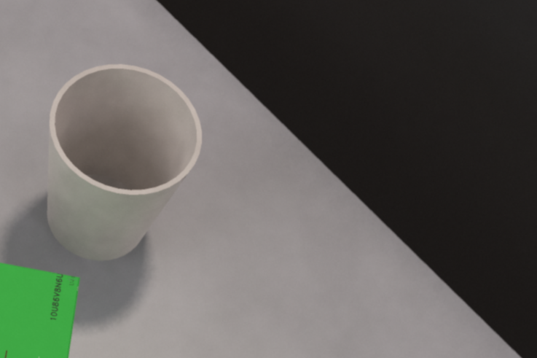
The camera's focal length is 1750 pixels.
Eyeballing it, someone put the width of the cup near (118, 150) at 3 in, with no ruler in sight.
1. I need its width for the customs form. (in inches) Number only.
3.3
